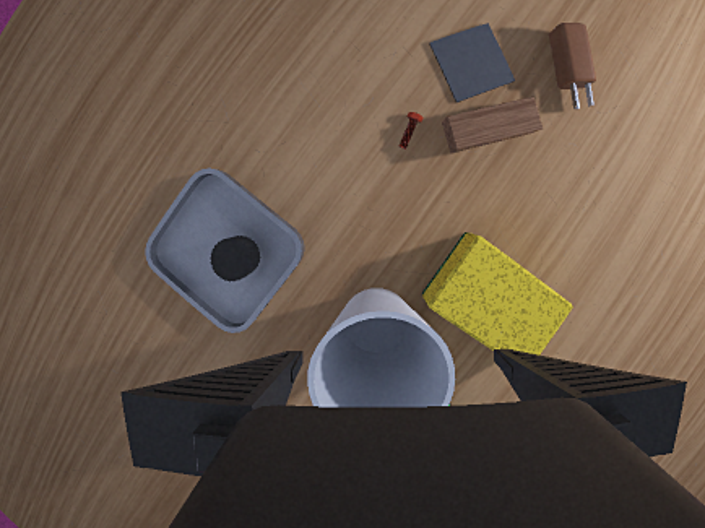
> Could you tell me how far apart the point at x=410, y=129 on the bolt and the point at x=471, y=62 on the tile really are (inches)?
2.7
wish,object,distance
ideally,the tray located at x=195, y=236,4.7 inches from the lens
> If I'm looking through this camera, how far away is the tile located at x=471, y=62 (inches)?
11.6
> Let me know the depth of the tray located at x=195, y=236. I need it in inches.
12.5
